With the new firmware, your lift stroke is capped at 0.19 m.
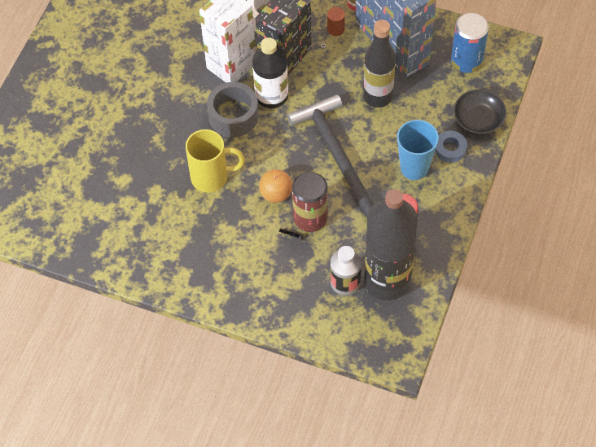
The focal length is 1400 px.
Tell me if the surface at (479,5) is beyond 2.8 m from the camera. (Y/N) Y.
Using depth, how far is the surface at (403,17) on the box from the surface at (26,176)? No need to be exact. 0.8 m.
